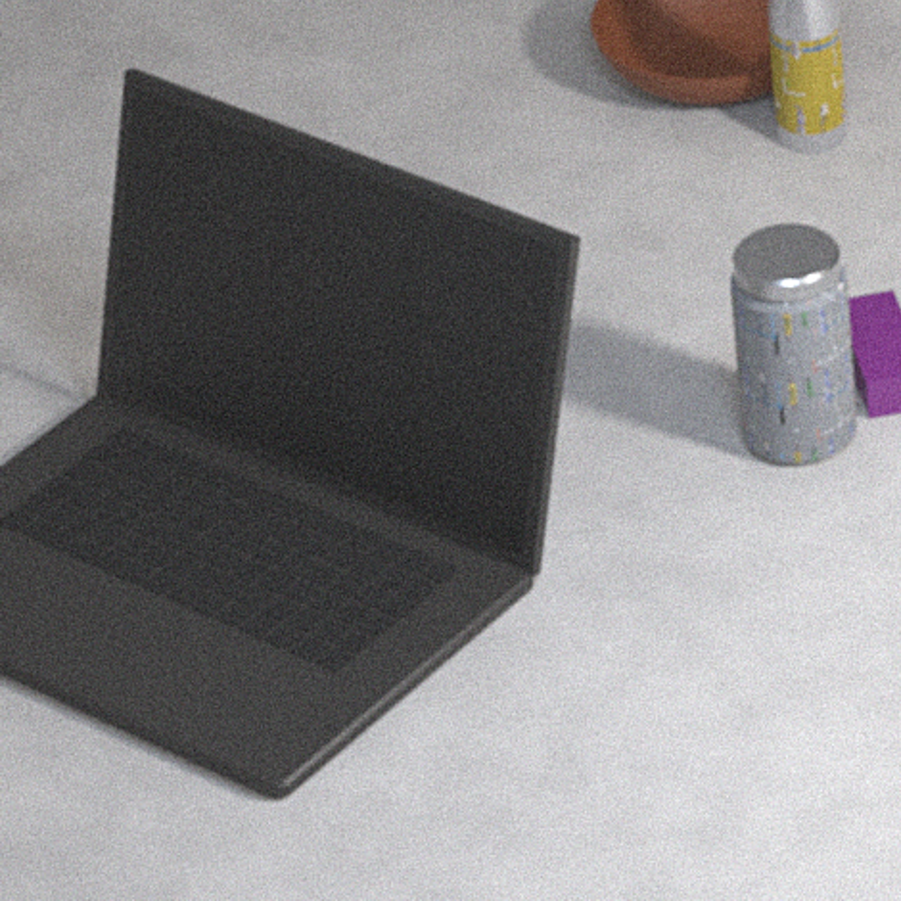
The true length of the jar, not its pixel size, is 0.14 meters.
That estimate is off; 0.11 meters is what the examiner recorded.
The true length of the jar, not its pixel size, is 0.11 meters.
